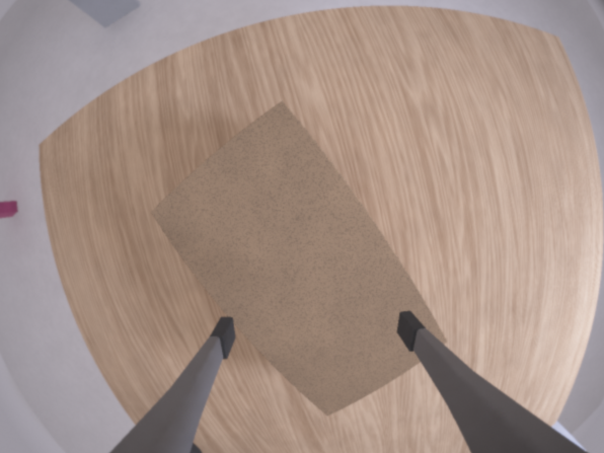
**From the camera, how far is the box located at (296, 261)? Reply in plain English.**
In camera coordinates, the box located at (296, 261) has a depth of 18.3 centimeters.

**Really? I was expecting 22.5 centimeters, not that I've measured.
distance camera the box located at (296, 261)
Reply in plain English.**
The range from the camera to the box located at (296, 261) is 18.3 centimeters.

